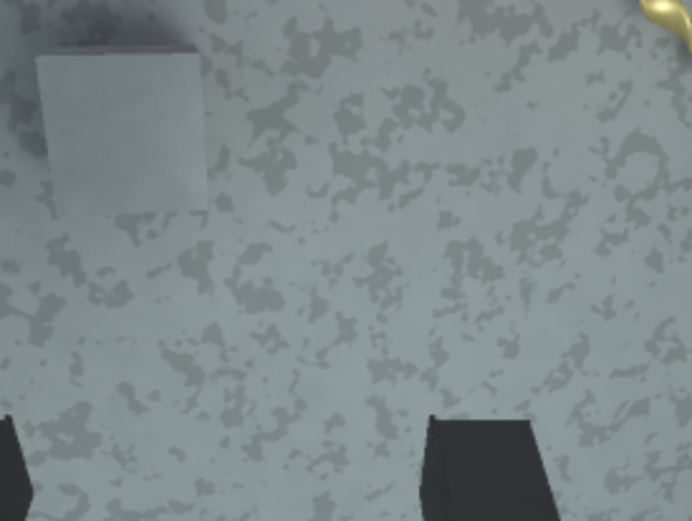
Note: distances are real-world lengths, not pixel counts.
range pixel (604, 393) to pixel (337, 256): 9.1 centimeters.
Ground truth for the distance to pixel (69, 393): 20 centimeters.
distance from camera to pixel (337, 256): 20.4 centimeters.
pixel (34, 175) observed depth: 18.4 centimeters.
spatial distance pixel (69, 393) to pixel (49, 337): 1.5 centimeters.
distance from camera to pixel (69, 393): 20 centimeters.
